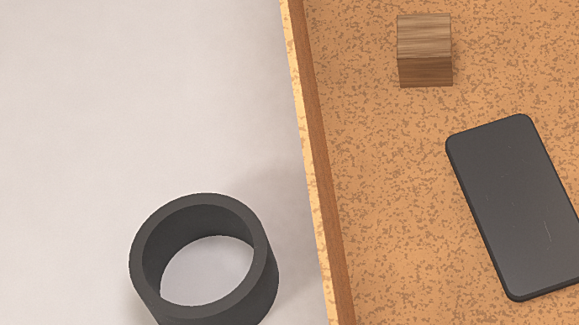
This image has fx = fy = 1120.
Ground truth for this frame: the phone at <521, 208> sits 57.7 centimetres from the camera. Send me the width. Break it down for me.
Depth = 57.7 cm (your figure)
Opposite edges: (476, 225), (564, 188)
Apparent span = √((564 − 476)² + (225 − 188)²) = 95 px
Physical span = depth × apparent span ÷ focal length = 57.7 × 95 ÷ 1120 = 4.9 cm
